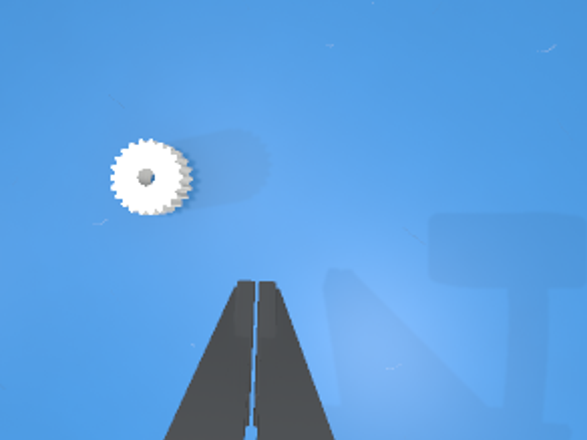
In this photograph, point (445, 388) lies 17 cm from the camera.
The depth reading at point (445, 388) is 17 cm.
